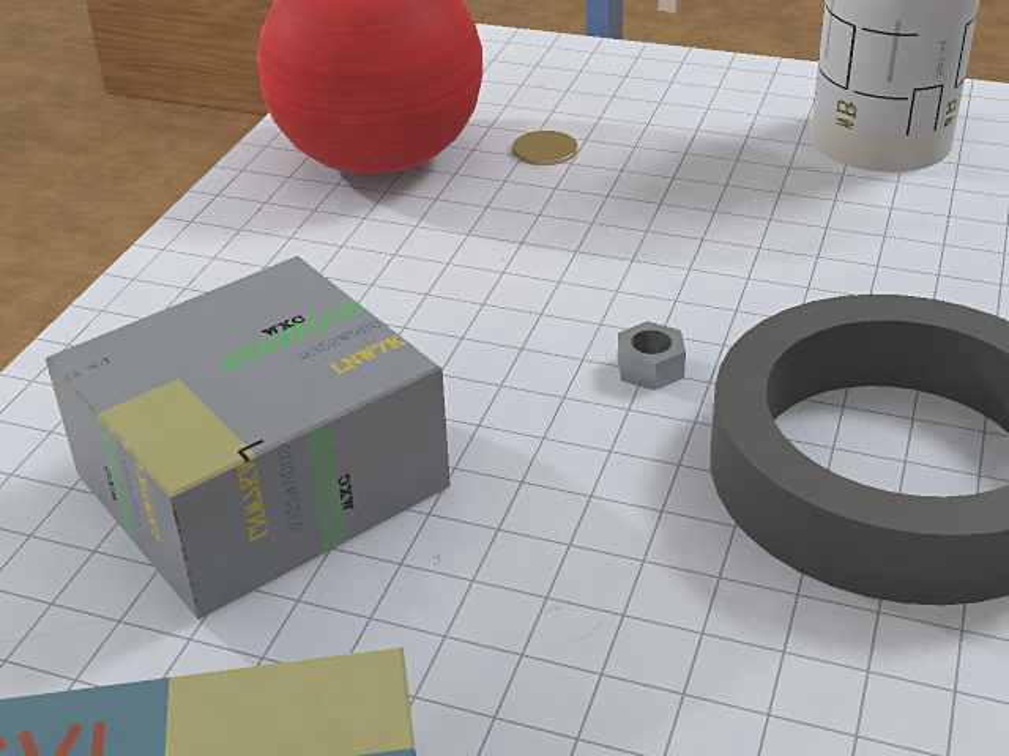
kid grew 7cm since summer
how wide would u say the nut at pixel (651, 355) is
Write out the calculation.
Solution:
Distance ≈ 41.7 cm
Endpoints: (618, 355), (685, 355)
Size in pixels = 685 - 618 = 67 px
Focal length ≈ 1400 px
Physical size = distance * size in pixels / focal length = 41.7 * 67 / 1400 = 2.0 cm
